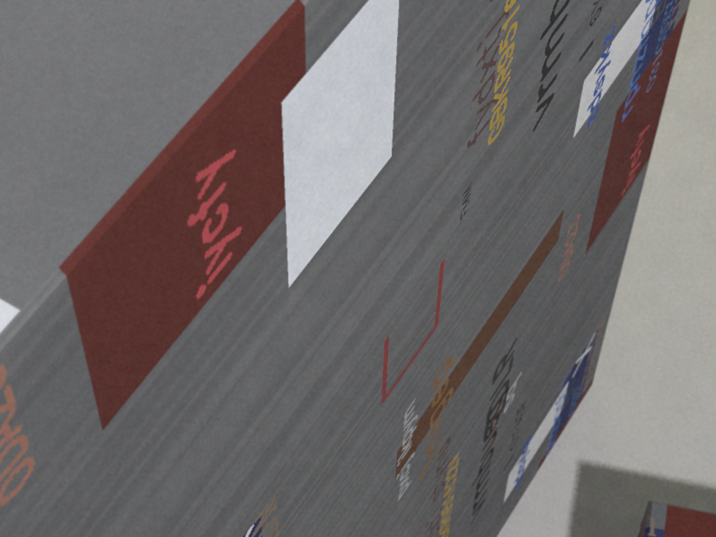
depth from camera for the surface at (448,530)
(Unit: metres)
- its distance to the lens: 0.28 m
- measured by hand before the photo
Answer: 0.28 m
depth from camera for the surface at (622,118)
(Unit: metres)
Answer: 0.25 m
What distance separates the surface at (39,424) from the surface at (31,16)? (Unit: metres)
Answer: 0.03 m
